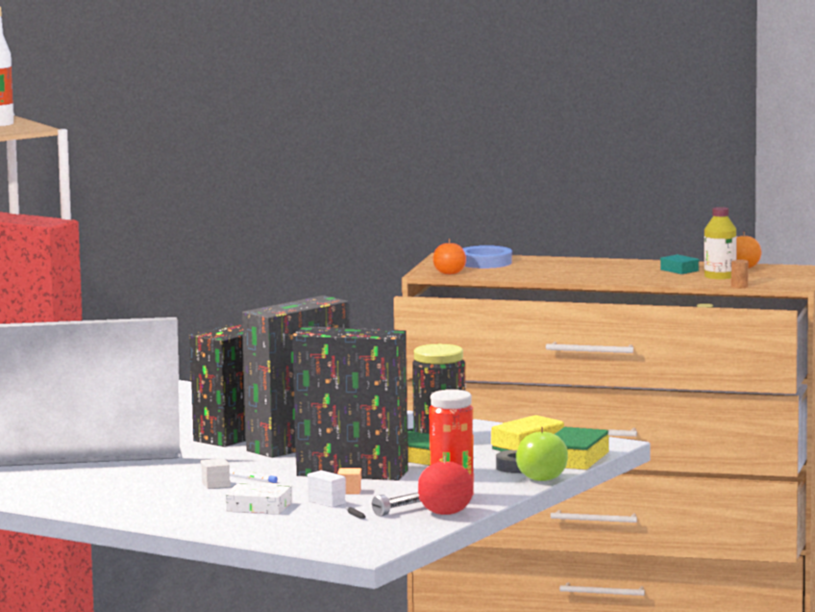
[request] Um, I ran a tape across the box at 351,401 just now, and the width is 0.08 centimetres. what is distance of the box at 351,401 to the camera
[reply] Around 551 centimetres
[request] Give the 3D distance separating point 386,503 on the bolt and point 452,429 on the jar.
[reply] Around 15 centimetres
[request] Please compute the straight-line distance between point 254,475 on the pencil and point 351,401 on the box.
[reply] Around 18 centimetres
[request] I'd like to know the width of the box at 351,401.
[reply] I think there's been a mix-up: it looks like 17 centimetres, not 0.08 centimetres.
